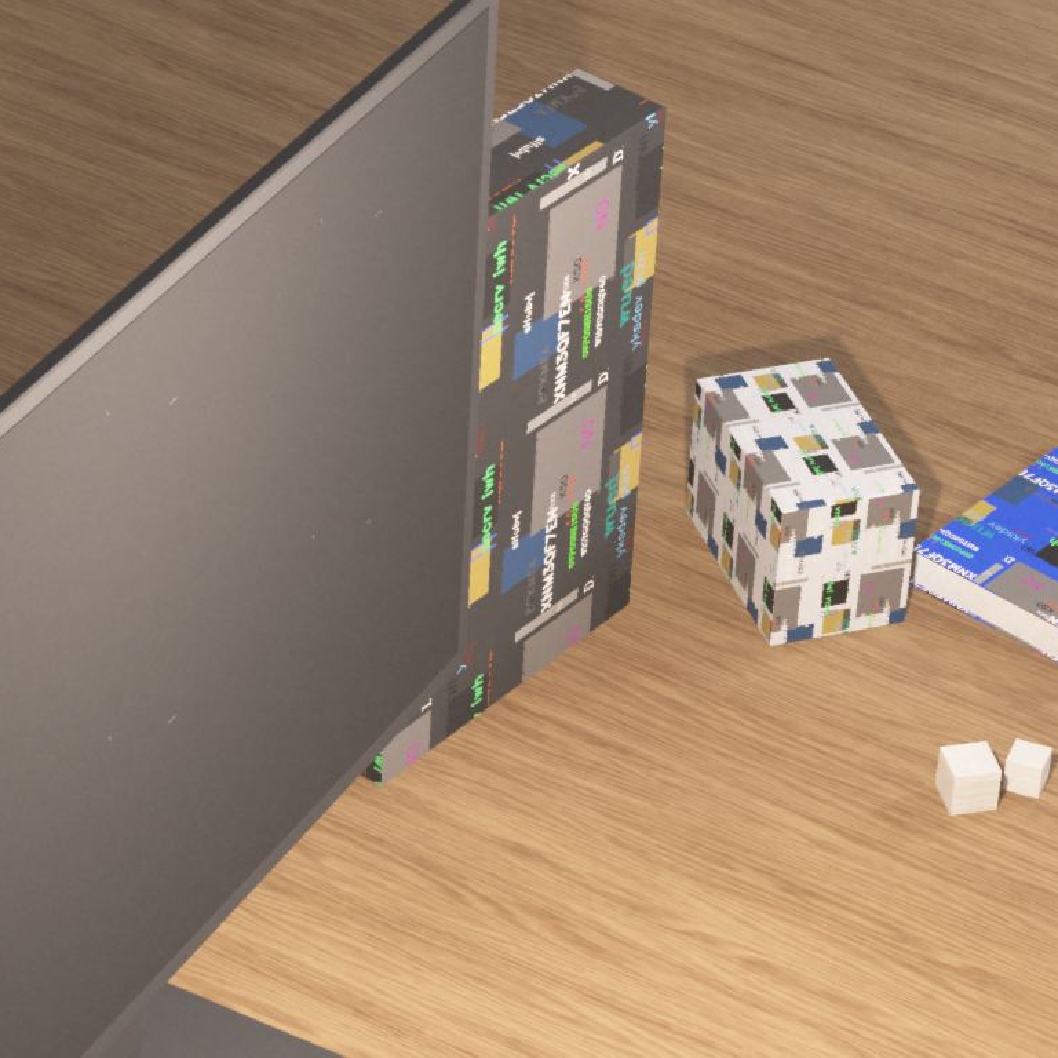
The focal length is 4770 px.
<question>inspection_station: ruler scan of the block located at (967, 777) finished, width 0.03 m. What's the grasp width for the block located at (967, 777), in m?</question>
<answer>It's 0.03 m, as stated.</answer>
